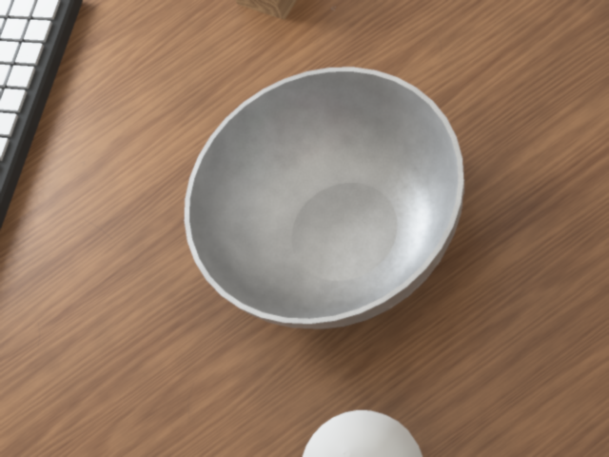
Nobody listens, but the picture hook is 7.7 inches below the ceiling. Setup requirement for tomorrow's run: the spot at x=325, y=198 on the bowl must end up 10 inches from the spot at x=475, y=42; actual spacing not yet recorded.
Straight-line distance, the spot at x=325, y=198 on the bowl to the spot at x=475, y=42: 5.6 inches.
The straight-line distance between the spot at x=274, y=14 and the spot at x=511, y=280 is 10.3 inches.
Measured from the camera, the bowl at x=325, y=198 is 34.7 inches away.
